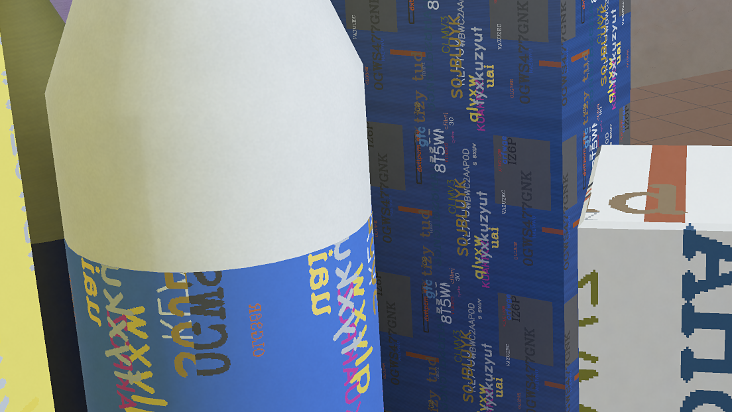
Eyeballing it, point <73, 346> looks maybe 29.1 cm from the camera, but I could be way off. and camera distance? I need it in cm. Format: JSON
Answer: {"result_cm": 40}
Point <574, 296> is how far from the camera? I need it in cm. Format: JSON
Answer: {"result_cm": 40.8}
